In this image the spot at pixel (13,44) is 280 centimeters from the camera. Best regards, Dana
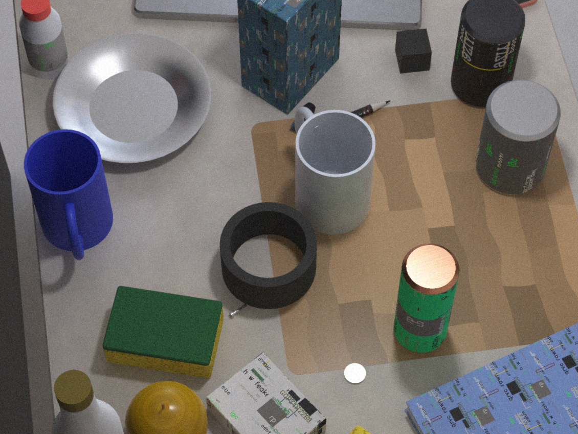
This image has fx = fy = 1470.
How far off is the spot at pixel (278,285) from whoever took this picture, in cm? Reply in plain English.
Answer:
Relative to the camera, the spot at pixel (278,285) sits at a depth of 149 centimeters.
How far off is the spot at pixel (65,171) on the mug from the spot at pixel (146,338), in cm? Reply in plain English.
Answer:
Measured in 3D, the distance from the spot at pixel (65,171) on the mug to the spot at pixel (146,338) is 22 centimeters.
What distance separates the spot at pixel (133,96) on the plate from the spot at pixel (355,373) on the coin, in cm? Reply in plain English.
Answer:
As the crow flies, the spot at pixel (133,96) on the plate to the spot at pixel (355,373) on the coin is 42 centimeters.
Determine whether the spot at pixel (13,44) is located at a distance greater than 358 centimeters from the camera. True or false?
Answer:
false
